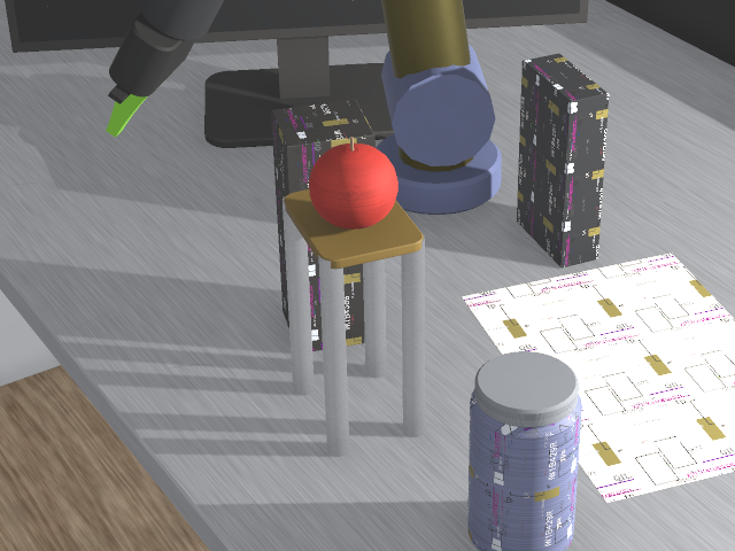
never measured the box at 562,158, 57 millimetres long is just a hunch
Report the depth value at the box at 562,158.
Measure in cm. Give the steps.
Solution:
Real size ≈ 18.7 cm
Edge pixels: (558, 264), (566, 59)
Size in pixels = √((566 - 558)² + (264 - 59)²) = 205 px
Focal length ≈ 1600 px
Distance from the camera = focal length × real size / size in pixels = 1600 × 18.7 / 205 = 146.0 cm
